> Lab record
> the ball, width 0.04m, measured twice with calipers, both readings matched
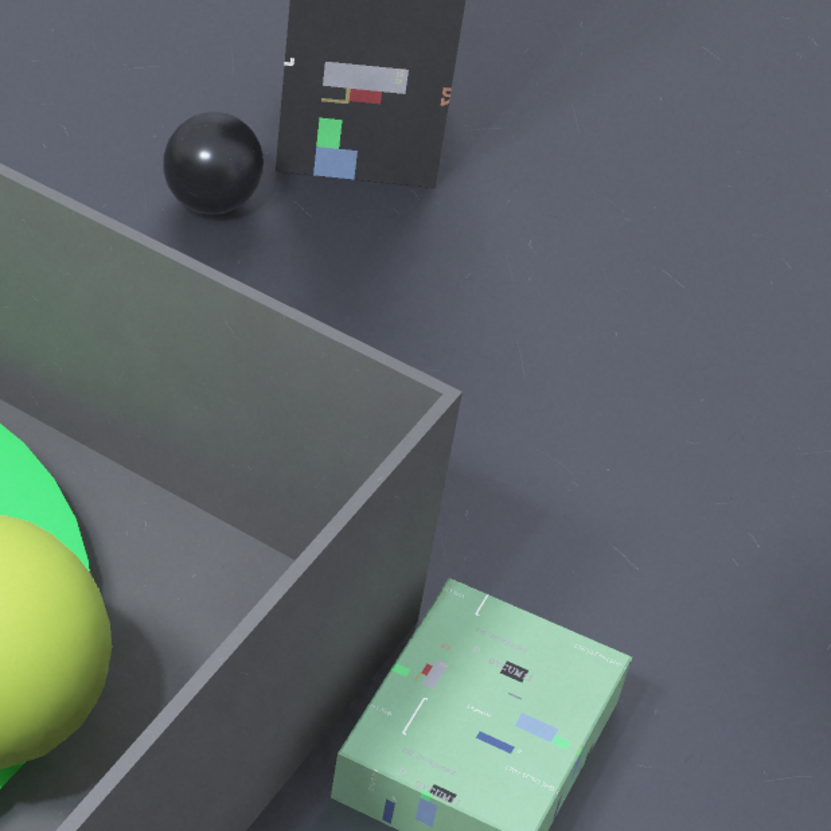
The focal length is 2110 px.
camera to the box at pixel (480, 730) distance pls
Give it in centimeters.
67.9 centimetres from the camera.
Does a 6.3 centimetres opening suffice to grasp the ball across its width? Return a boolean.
True
